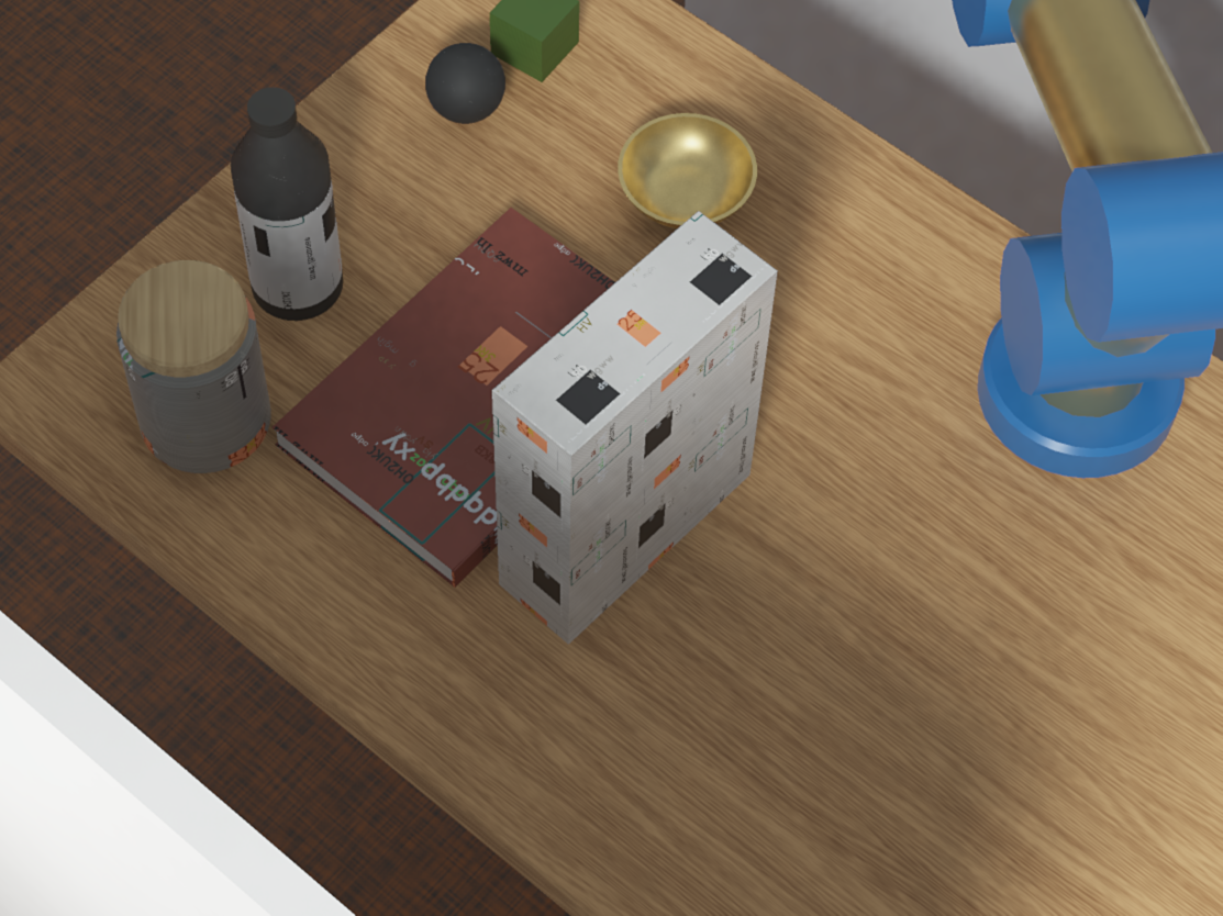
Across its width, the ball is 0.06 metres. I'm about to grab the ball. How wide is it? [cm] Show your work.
True size = 6.0 cm (from the question)
No estimate is needed, so the answer is 6.0 cm.
